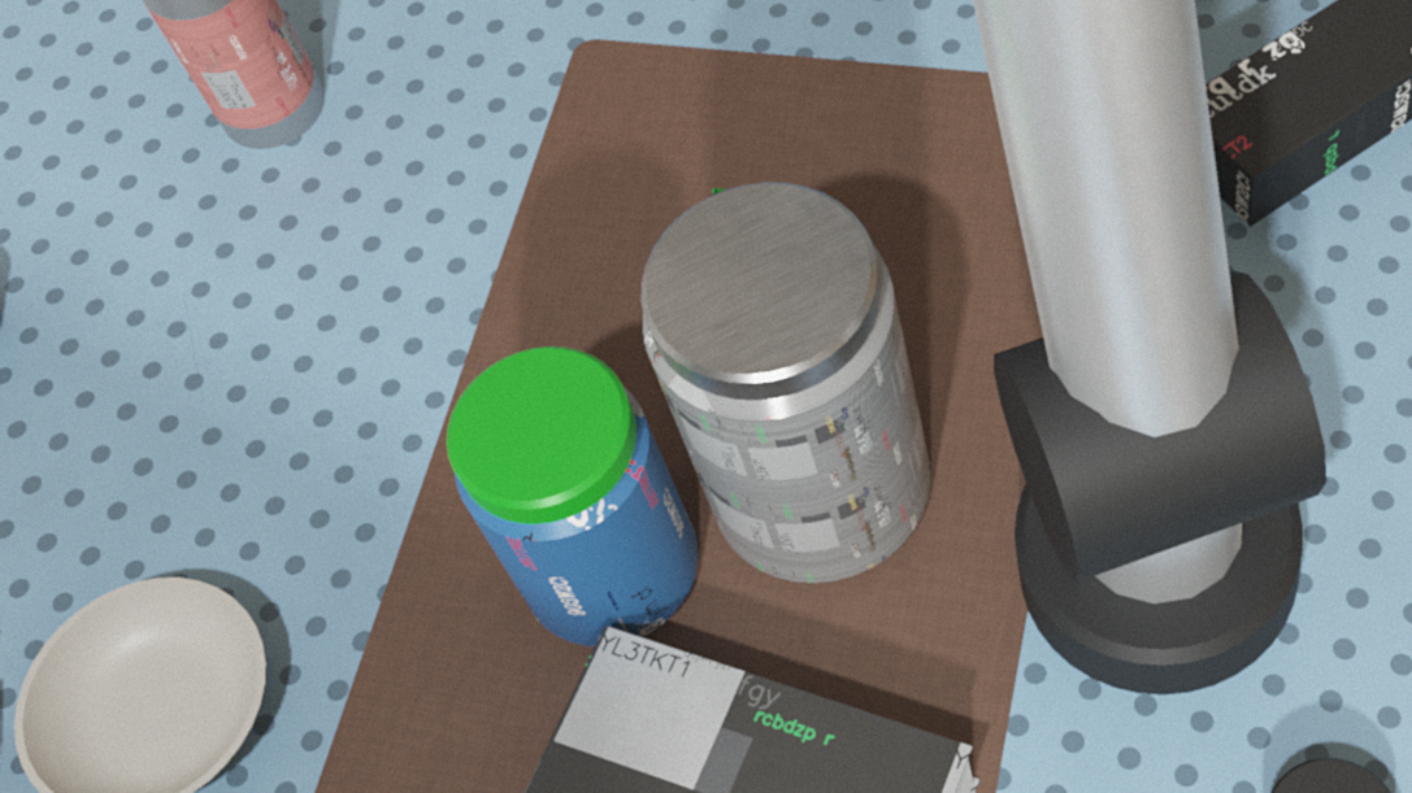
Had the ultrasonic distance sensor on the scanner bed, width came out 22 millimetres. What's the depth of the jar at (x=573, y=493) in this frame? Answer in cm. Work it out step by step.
Real span ≈ 6.3 cm
Edges: (485, 535), (661, 458)
Span in pixels = √((661 - 485)² + (535 - 458)²) = 192 px
Focal length ≈ 2100 px
Depth = focal length × real span / span in pixels = 2100 × 6.3 / 192 = 68.9 cm
